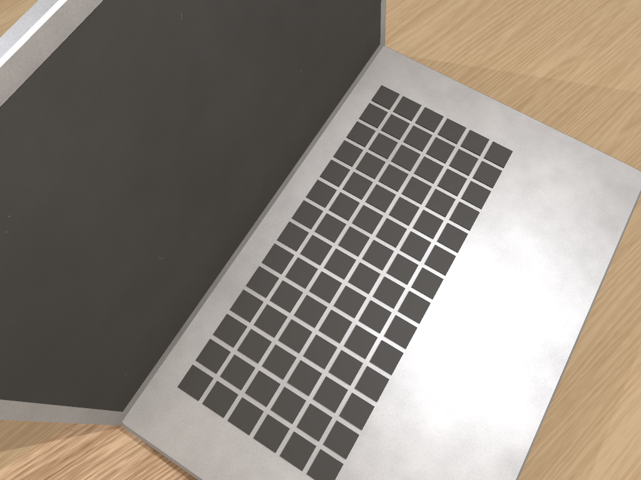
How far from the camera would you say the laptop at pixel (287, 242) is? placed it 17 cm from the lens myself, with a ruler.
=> 17 cm.
